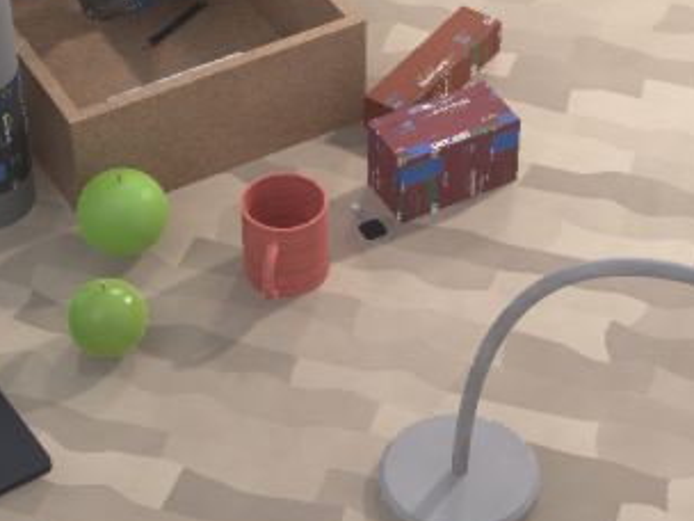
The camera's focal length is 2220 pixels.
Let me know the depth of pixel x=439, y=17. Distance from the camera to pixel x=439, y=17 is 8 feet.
The distance between the lens and pixel x=439, y=17 is 8 feet.

